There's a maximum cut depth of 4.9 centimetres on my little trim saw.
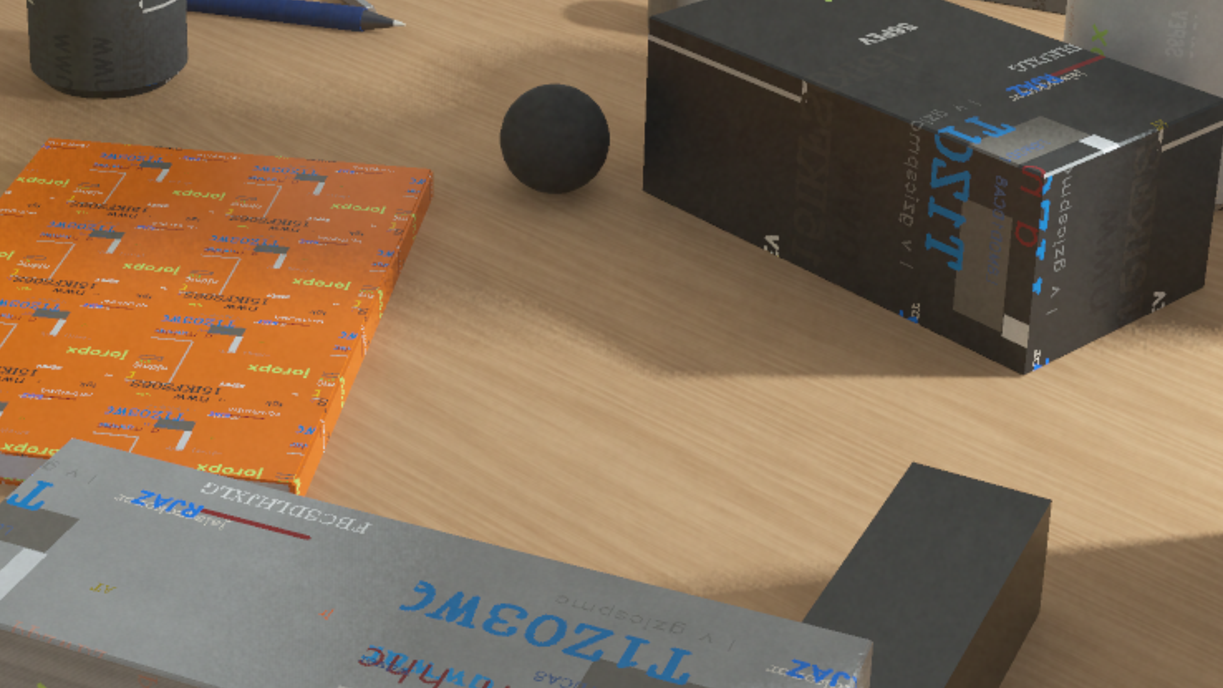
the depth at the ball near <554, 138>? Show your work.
True size ≈ 3.8 cm
Opposite edges: (501, 139), (609, 139)
Apparent size = 609 - 501 = 108 px
Focal length ≈ 2380 px
Depth = focal length · true size / apparent size = 2380 · 3.8 / 108 = 83.7 cm
